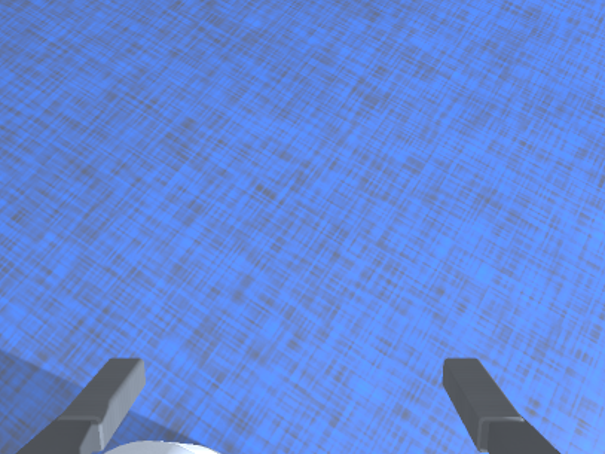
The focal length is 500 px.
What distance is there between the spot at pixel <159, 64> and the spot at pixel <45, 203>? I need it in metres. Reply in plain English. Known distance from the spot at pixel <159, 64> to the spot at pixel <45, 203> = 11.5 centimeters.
I get 0.115 m.
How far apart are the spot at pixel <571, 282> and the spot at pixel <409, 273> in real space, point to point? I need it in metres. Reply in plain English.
Straight line: 0.09 m.
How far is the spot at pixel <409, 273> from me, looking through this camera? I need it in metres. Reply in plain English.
0.271 m from the camera.
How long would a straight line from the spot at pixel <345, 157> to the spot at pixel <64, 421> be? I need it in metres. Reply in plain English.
It comes to 0.229 m.
